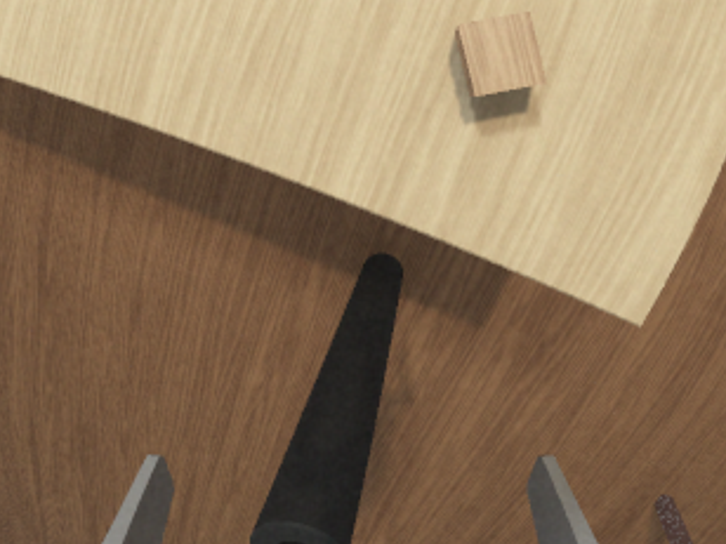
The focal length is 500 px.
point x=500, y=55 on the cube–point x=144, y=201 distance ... 105.1 centimetres.
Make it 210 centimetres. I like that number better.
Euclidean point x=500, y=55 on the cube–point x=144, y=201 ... 105.1 centimetres.
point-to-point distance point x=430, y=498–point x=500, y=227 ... 119.7 centimetres.
